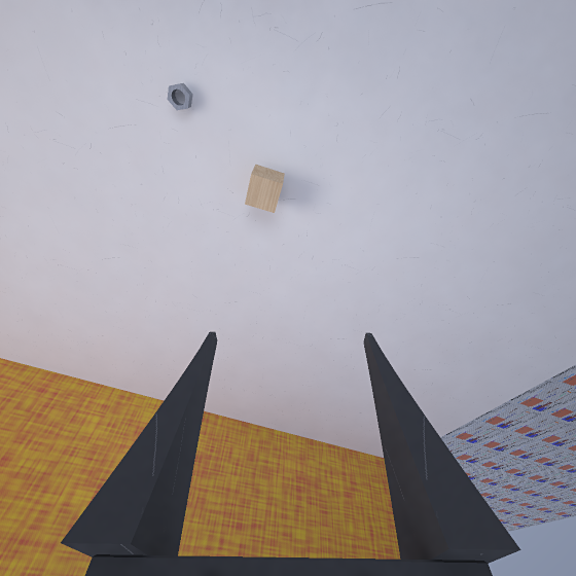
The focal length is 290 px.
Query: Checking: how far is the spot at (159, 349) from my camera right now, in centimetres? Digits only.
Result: 52
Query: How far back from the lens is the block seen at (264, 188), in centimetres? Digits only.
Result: 29.5
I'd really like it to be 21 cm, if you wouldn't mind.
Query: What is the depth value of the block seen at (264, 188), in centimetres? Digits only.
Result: 29.5
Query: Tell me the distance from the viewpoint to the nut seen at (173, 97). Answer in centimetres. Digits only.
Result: 27.1
